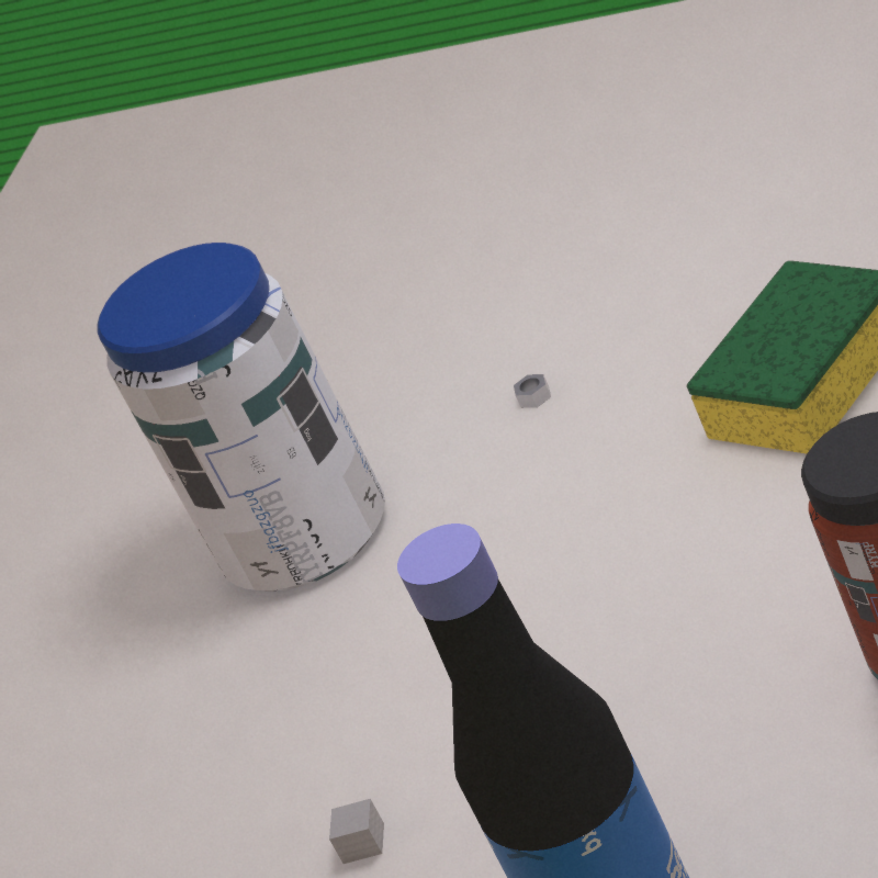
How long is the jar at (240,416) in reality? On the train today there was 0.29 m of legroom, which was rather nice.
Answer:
0.169 m
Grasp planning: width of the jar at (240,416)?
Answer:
0.085 m
